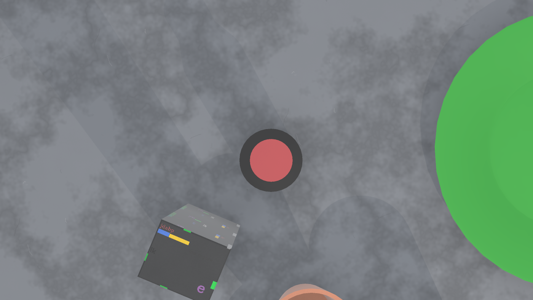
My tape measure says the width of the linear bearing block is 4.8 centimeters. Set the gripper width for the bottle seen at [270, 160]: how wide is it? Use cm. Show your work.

Distance from the camera ≈ 63.6 cm
Edge pixels: (248, 138), (293, 182)
Apparent size = √((293 - 248)² + (182 - 138)²) = 63 px
Focal length ≈ 870 px
Actual size = distance from the camera × apparent size / focal length = 63.6 × 63 / 870 = 4.6 cm
